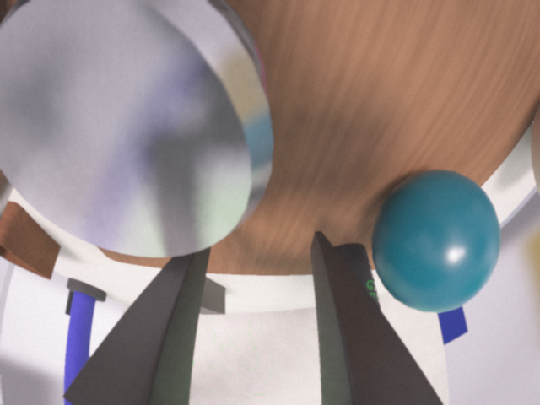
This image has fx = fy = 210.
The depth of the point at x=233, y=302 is 292 mm.
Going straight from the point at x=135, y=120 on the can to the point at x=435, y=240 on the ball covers 83 mm.
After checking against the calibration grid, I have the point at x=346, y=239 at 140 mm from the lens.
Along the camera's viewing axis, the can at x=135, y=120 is 25 mm out.
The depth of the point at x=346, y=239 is 140 mm.
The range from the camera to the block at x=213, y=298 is 190 mm.
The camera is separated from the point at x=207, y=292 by 183 mm.
